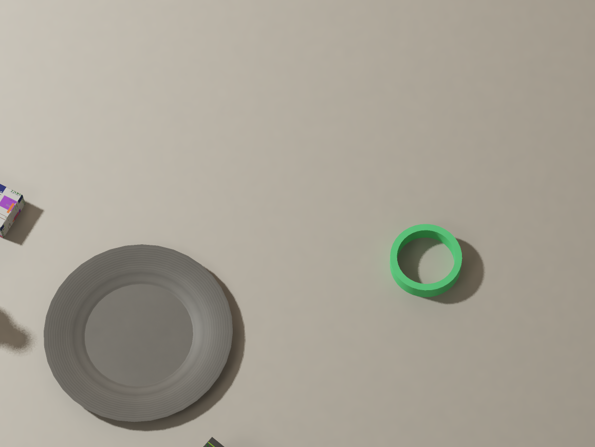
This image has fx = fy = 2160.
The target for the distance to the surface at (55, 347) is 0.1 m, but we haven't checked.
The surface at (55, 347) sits 2.79 m from the camera.
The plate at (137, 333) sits 2.8 m from the camera.
